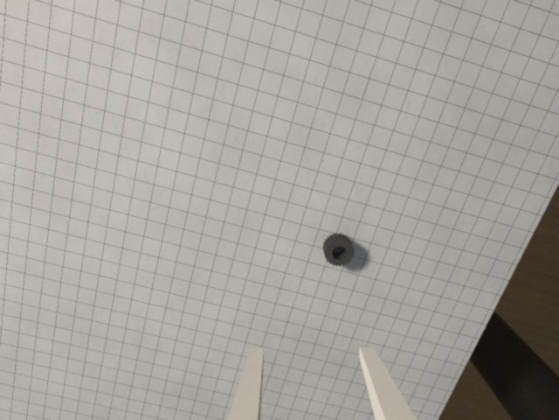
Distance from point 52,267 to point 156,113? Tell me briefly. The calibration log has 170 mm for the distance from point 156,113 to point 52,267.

A straight line from point 156,113 to point 52,267 would be 170 mm long.

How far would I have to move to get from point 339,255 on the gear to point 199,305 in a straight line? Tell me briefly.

The direct distance between point 339,255 on the gear and point 199,305 works out to 137 mm.

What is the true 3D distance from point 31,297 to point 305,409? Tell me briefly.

The distance from point 31,297 to point 305,409 is 285 mm.

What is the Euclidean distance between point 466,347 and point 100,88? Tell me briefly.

As the crow flies, point 466,347 to point 100,88 is 398 mm.

